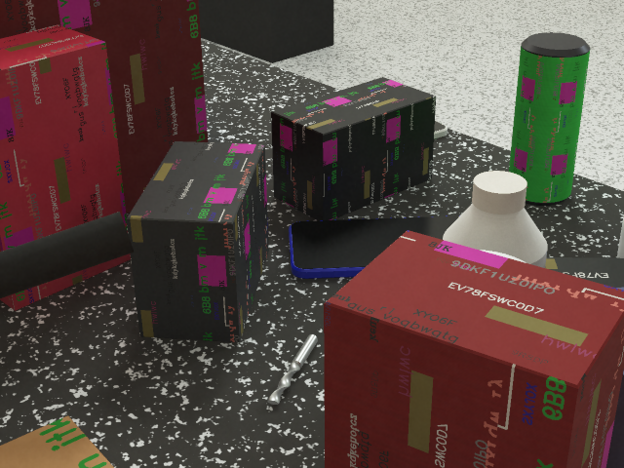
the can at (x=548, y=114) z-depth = 750 mm
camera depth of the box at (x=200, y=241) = 591 mm
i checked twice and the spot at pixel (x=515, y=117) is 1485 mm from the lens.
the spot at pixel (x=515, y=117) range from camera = 1485 mm
